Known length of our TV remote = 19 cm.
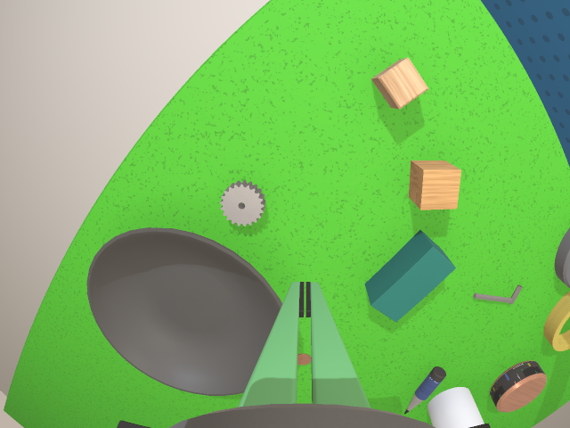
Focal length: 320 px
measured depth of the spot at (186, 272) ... 28 cm.
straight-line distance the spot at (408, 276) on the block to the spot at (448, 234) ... 6 cm.
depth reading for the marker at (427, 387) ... 31 cm.
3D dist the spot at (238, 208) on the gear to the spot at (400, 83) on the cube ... 15 cm.
